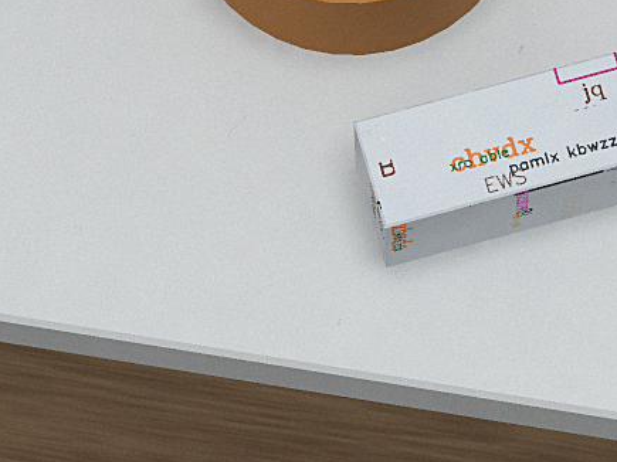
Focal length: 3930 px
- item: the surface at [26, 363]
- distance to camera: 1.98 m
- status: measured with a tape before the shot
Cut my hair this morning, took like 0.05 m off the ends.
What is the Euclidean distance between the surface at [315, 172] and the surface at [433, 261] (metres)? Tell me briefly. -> The 3D distance between the surface at [315, 172] and the surface at [433, 261] comes to 0.05 m.
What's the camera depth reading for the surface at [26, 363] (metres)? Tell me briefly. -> The surface at [26, 363] has a depth from the camera of 1.98 m.
